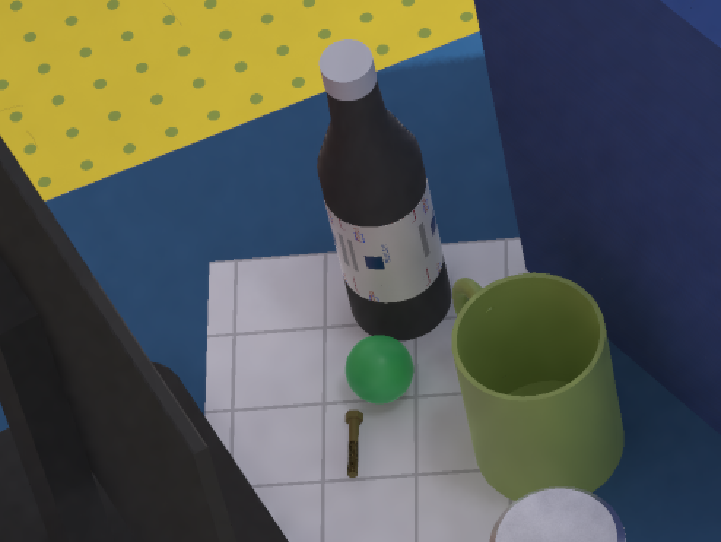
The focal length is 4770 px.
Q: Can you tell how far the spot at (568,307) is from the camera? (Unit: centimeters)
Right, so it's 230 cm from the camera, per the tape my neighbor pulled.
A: 230 cm
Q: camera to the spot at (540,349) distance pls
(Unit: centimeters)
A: 234 cm
